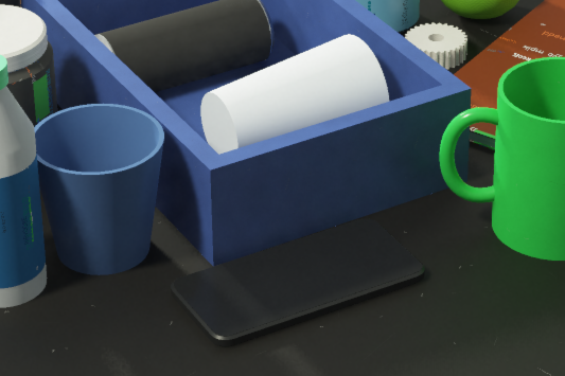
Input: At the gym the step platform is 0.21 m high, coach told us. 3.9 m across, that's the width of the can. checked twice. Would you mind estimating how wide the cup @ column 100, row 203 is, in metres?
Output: 0.07 m
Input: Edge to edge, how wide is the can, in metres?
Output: That 3.9 m doesn't fit this picture. I'd estimate 0.05 m.
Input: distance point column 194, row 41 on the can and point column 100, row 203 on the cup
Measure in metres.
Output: 0.25 m
